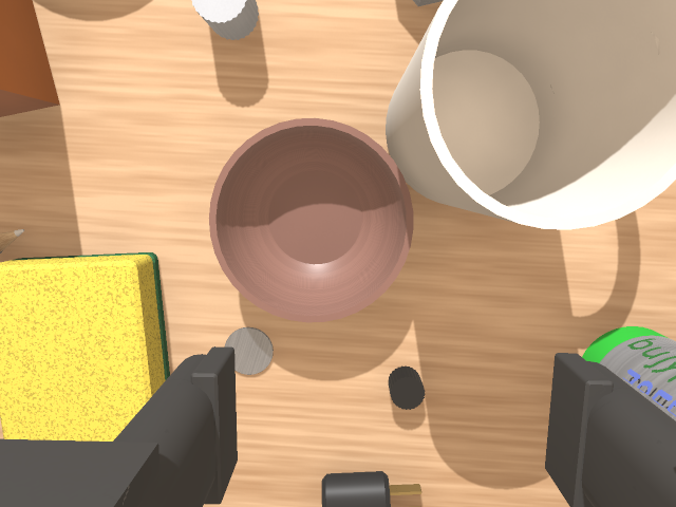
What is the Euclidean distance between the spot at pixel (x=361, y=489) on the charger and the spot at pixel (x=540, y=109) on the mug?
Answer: approx. 20.1 centimetres
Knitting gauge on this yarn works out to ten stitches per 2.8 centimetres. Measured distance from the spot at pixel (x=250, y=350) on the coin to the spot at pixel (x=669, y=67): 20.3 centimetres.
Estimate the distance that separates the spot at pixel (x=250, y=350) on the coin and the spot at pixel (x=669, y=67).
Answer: 20.3 centimetres
